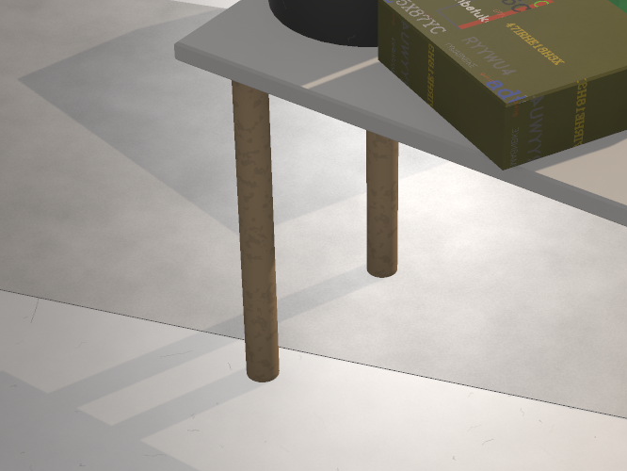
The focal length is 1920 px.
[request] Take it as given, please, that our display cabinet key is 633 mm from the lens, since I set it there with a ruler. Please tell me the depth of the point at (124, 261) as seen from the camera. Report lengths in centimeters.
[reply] 84 cm or so.
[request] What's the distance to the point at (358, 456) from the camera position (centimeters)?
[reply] 73.6 cm.
